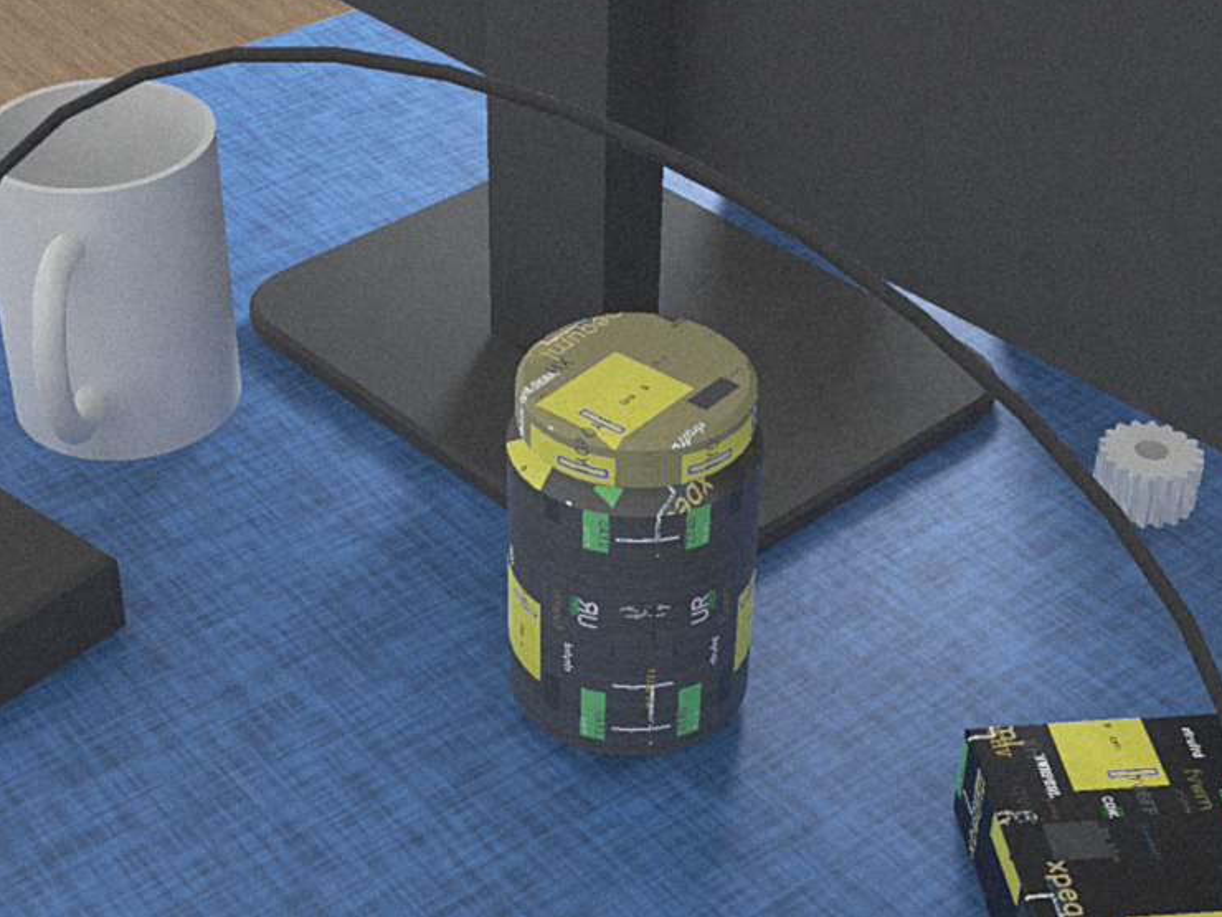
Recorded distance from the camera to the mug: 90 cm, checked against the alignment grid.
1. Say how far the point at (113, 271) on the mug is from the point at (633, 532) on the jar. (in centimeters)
27.9 cm.
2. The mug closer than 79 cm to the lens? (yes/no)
No.
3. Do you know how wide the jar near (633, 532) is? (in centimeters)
8.5 cm.
